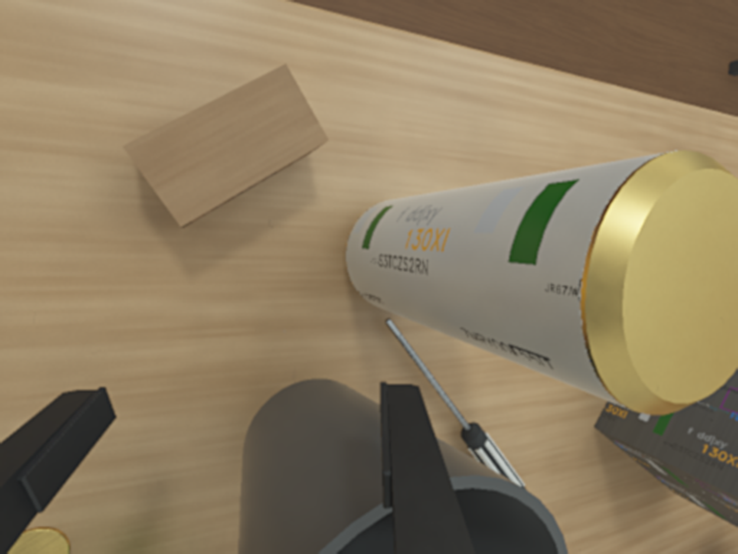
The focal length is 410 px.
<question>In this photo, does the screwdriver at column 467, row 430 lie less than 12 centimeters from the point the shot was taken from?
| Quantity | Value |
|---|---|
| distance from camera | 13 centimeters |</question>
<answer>no</answer>
